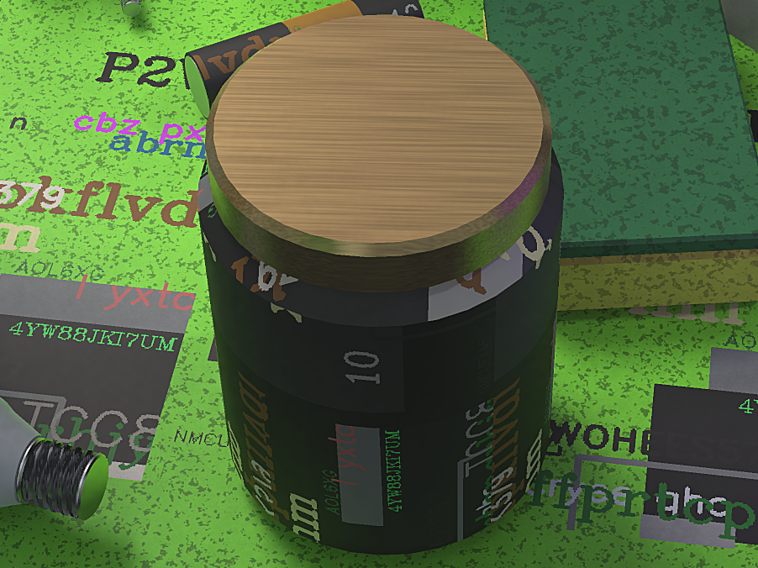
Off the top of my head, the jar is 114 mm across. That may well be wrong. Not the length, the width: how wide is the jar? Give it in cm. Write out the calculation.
Distance: about 44.9 cm
Opposite edges: (211, 307), (559, 261)
Size in pixels = sqrt((559 - 211)^2 + (307 - 261)^2) = 351 px
Focal length: about 2030 px
Real size = distance * size in pixels / focal length = 44.9 * 351 / 2030 = 7.8 cm
